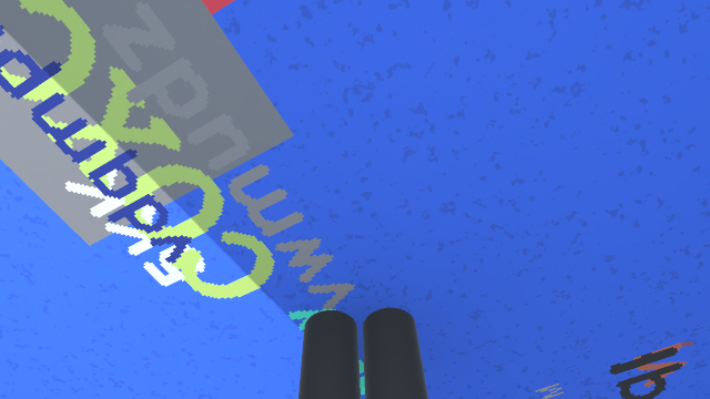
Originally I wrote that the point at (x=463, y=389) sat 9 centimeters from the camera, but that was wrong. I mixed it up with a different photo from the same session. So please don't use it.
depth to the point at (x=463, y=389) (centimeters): 9.8
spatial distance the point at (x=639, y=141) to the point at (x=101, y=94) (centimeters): 7.3
